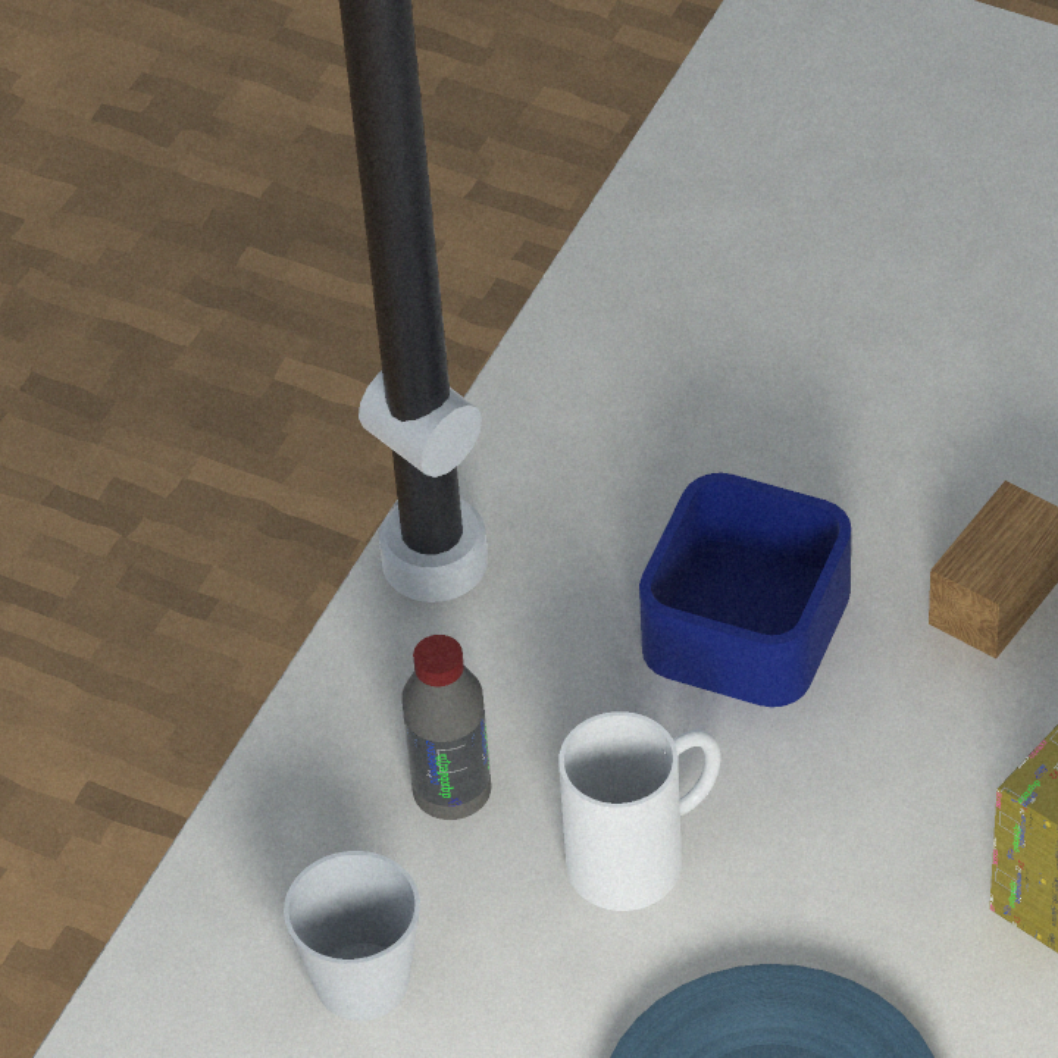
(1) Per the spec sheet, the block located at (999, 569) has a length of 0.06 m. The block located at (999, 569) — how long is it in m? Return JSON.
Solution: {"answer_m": 0.06}
